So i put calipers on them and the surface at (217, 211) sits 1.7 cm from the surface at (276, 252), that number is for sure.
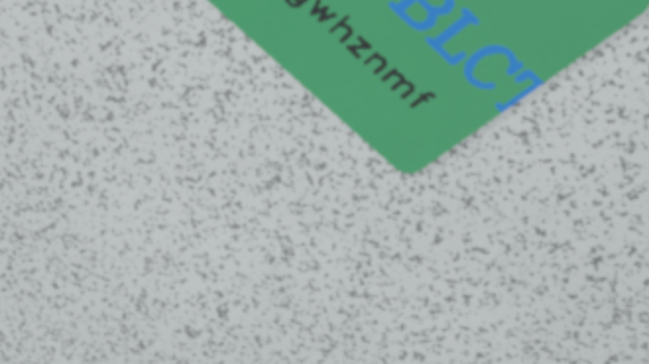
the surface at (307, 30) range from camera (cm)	23.3
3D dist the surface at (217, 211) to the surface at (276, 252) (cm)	1.7
